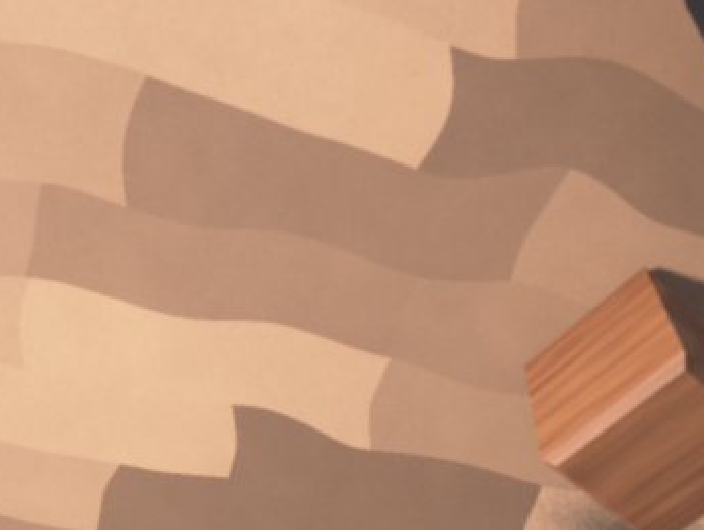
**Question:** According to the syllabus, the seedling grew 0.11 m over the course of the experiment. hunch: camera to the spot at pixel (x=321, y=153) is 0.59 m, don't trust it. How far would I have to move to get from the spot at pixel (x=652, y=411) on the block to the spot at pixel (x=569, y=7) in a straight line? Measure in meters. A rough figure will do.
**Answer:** About 0.06 m.

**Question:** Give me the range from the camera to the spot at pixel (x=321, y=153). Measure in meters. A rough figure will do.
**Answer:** About 0.13 m.

